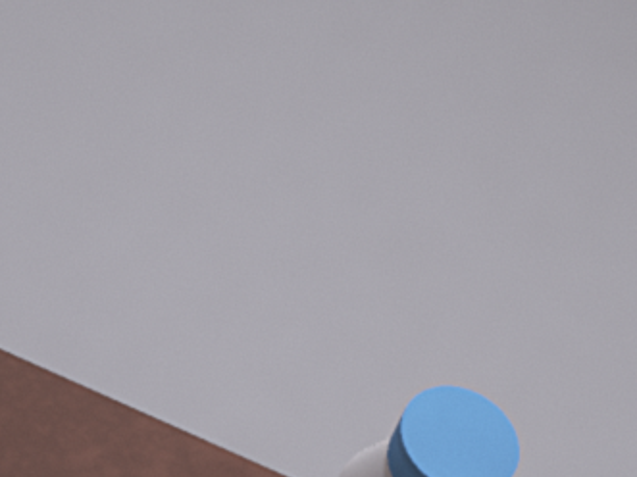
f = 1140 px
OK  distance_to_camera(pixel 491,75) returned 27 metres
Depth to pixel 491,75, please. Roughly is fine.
That 27 metres doesn't fit this picture. I'd estimate 1.7 metres.
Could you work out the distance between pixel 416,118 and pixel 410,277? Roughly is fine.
0.3 metres.
